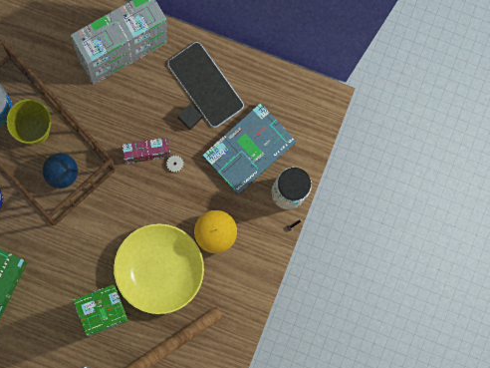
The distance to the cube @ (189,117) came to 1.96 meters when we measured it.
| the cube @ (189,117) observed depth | 1.96 meters |
